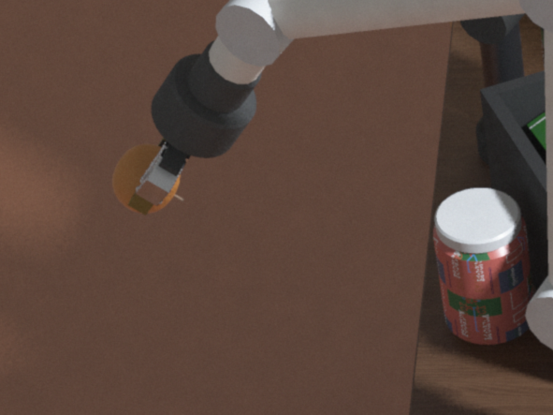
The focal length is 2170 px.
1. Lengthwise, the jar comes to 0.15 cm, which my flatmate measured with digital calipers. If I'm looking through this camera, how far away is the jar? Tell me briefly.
Close to 1.97 m.
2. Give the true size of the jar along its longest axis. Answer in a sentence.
0.15 cm can't be right. It looks like about 0.15 m.
